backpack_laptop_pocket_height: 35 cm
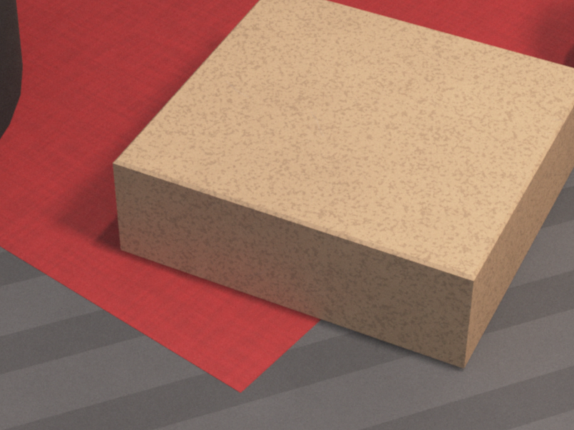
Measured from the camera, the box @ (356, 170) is 39 cm away.
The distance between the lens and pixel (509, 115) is 41 cm.
